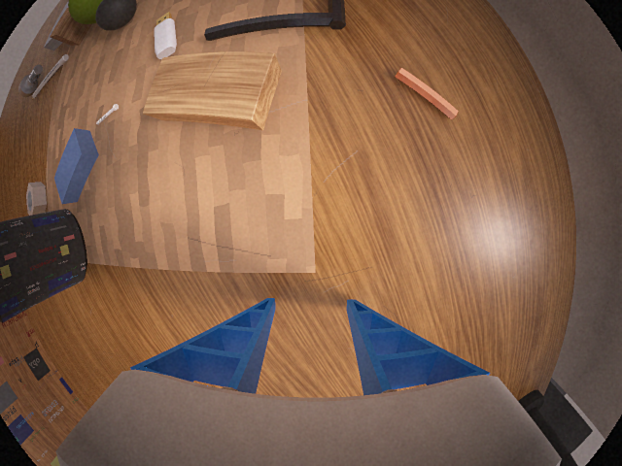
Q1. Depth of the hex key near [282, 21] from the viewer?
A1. About 0.084 metres.

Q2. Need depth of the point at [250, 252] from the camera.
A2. About 0.118 metres.

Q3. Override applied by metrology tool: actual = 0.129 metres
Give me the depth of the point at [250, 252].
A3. 0.129 metres.

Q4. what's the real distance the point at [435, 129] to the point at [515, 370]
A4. About 0.268 metres.

